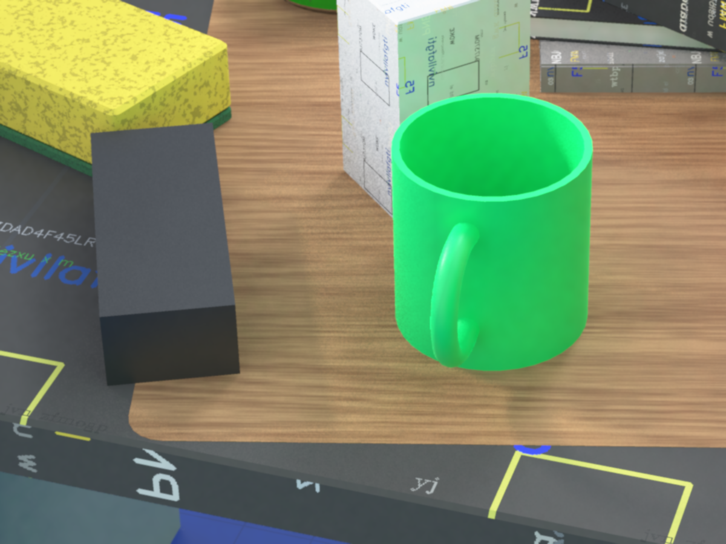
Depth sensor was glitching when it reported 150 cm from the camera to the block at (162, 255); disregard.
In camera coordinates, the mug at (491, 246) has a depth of 91.4 cm.
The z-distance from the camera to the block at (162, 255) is 95.9 cm.
